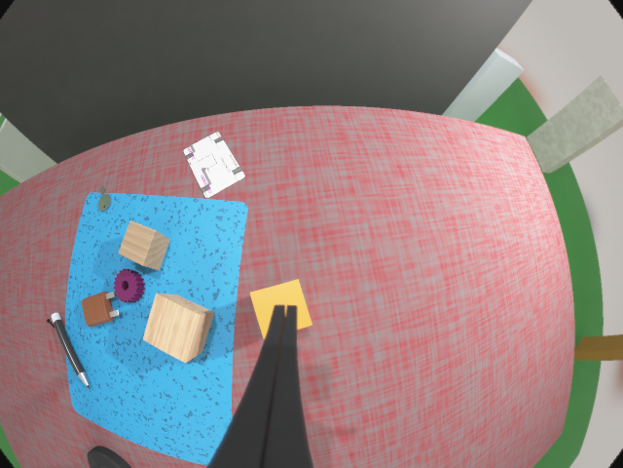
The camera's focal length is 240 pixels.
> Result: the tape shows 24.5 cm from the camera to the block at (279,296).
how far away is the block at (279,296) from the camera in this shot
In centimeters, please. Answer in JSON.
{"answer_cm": 24.5}
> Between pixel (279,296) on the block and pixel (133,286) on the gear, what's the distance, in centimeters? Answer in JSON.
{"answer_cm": 22.8}
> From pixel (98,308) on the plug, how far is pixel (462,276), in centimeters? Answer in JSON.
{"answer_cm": 62.8}
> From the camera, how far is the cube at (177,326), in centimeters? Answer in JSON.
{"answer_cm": 23.2}
